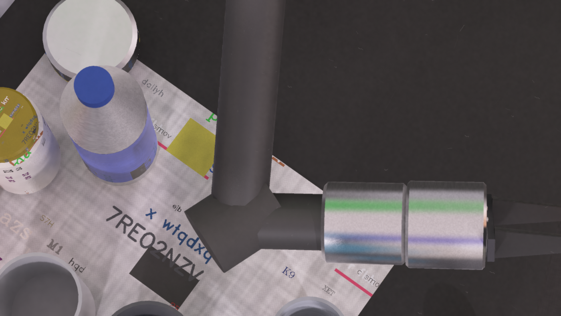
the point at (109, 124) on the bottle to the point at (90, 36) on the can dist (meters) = 0.18
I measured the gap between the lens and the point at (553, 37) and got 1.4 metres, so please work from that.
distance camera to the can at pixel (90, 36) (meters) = 1.36
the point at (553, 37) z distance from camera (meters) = 1.4
